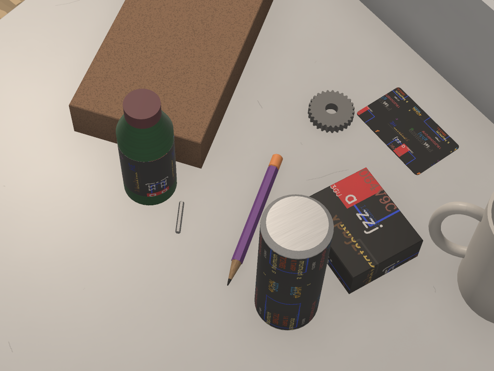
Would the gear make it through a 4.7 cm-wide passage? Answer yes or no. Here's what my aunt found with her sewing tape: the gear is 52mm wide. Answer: No
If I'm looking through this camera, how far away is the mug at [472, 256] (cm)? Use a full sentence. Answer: Measured from the camera, the mug at [472, 256] is 93.7 cm away.
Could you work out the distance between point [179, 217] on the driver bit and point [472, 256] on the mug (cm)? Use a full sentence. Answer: A string stretched from point [179, 217] on the driver bit to point [472, 256] on the mug would measure 30.1 cm.
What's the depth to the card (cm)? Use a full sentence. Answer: The card sits 109.1 cm from the camera.
